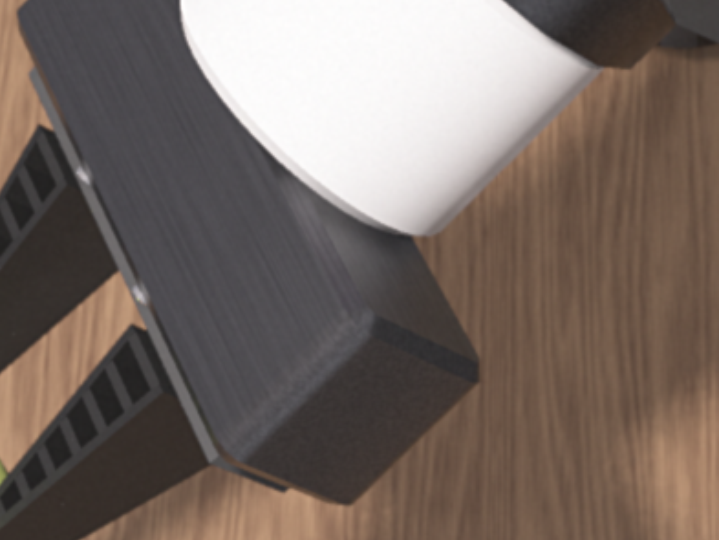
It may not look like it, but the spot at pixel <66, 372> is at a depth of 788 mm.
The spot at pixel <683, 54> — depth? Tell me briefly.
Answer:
Depth: 828 mm.
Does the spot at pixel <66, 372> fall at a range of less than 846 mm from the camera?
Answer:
yes
